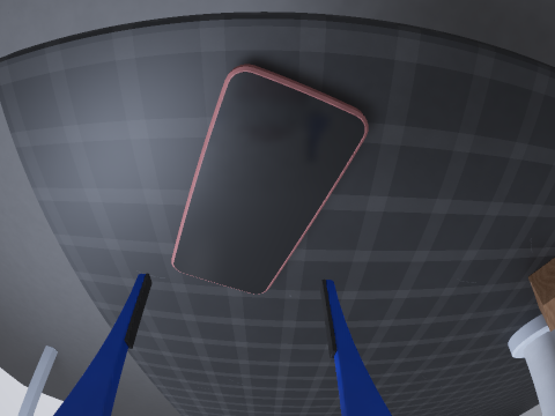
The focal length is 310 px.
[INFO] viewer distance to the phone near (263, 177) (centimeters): 15.8
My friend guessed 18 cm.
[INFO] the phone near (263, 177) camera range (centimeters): 15.8
